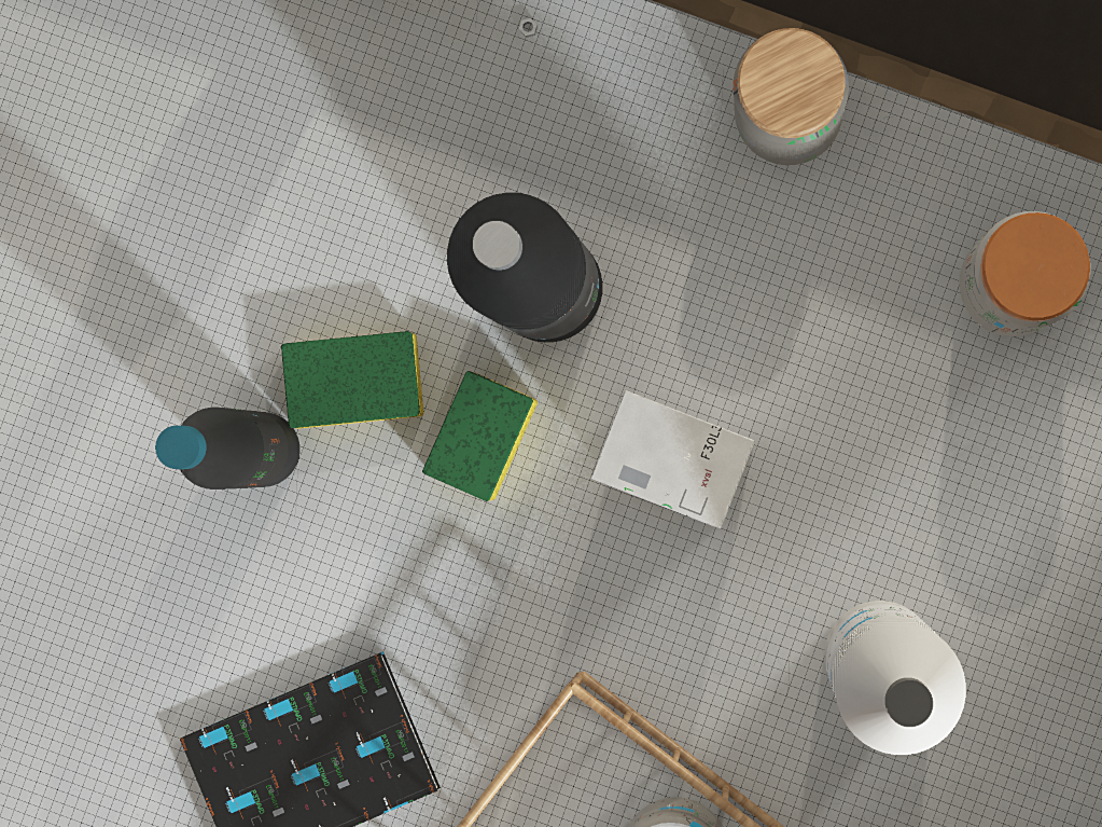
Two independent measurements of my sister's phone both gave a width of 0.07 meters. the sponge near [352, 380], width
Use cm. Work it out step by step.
Distance from the camera: about 154.9 cm
Endpoints: (348, 336), (356, 421)
Size in the image = sqrt((356 - 348)^2 + (421 - 336)^2) = 85 px
Focal length: about 1980 px
Real size = distance from the camera * size in the image / focal length = 154.9 * 85 / 1980 = 6.6 cm
